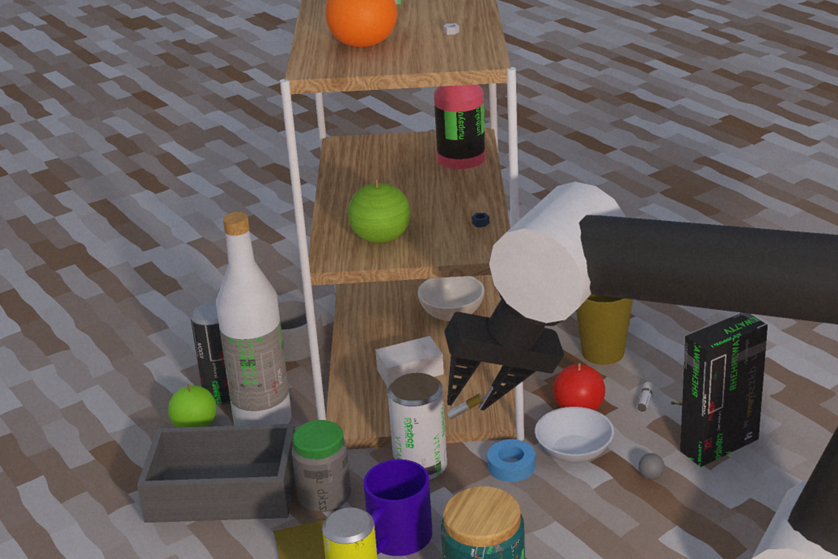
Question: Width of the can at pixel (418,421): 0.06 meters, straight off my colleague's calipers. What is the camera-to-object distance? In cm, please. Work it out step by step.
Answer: Physical size = 6.0 cm (as stated)
Edges: (390, 428), (444, 425)
Size in the image = √((444 − 390)² + (428 − 425)²) = 54 px
Focal length ≈ 1300 px
Depth = focal length × physical size / size in the image = 1300 × 6.0 / 54 = 144.4 cm
